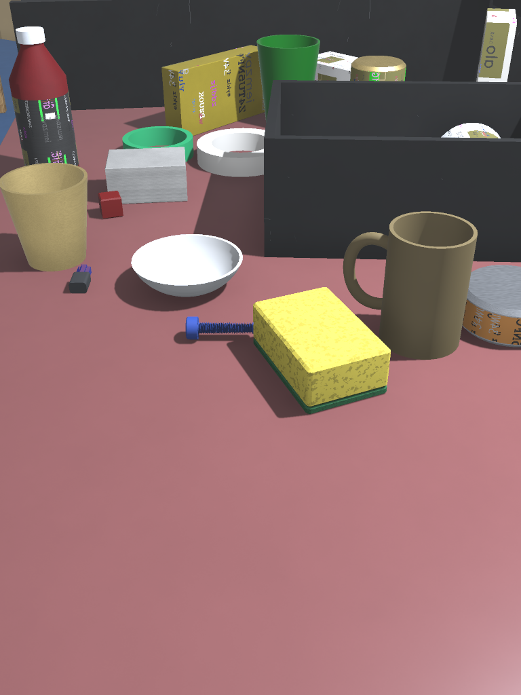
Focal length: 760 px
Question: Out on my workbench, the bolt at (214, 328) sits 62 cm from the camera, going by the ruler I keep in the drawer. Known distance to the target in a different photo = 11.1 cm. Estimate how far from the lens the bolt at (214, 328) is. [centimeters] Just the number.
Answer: 62

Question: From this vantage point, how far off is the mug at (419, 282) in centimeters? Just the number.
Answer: 56.4

